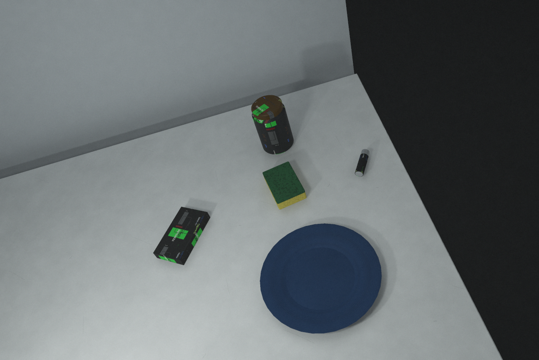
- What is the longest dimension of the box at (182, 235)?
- 0.126 meters
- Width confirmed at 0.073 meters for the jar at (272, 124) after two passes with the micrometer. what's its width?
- 0.073 meters
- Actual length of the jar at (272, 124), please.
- 0.136 meters
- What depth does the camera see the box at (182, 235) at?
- 0.943 meters
